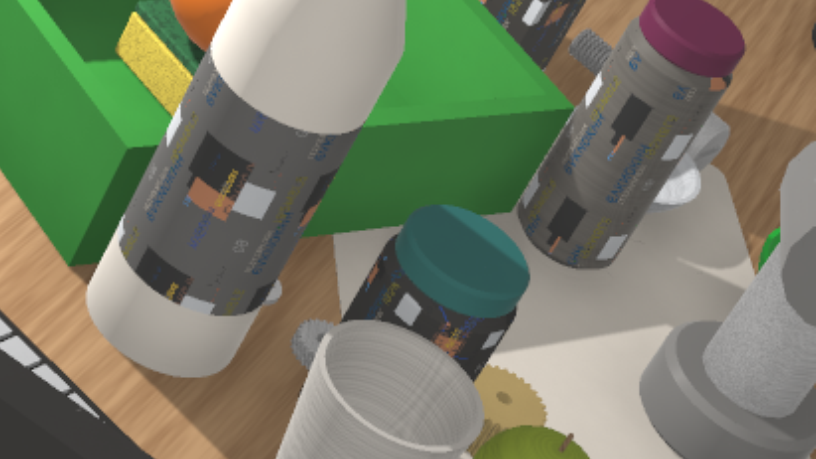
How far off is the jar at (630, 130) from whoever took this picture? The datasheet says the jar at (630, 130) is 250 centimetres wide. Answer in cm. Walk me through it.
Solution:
250 centimetres can't be right, so I'll go by the picture.
Actual size ≈ 5.7 cm
Endpoints: (583, 101), (677, 160)
Size in the image = √((677 − 583)² + (160 − 101)²) = 111 px
Focal length ≈ 2650 px
Depth = focal length × actual size / size in the image = 2650 × 5.7 / 111 = 136.1 cm
